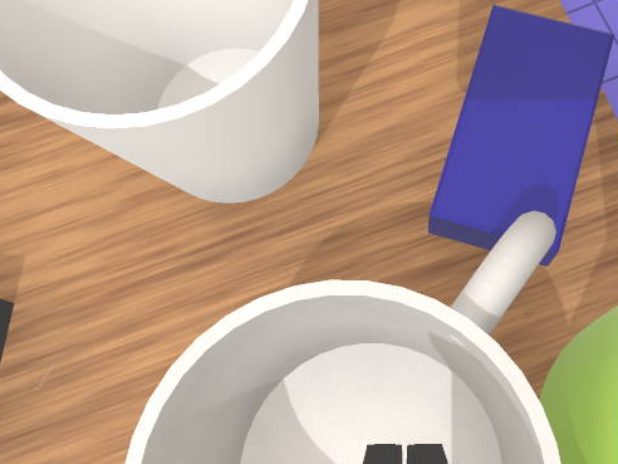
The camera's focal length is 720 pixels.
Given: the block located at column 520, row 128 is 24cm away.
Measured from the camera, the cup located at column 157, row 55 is 27.5cm away.
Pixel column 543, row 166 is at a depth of 23.5cm.
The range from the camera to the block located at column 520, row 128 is 24cm.
